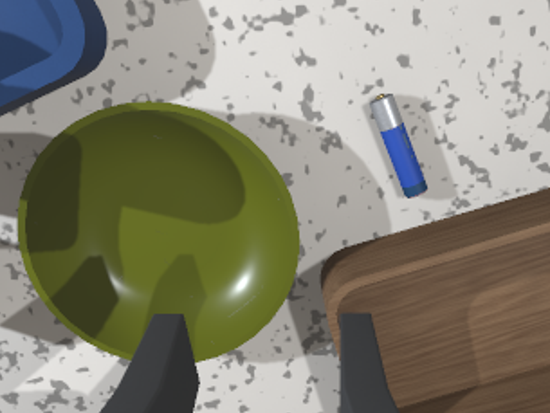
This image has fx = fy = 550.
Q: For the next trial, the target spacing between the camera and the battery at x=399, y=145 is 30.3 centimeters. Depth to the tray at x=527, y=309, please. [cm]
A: around 25.6cm
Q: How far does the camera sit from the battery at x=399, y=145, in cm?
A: around 23cm
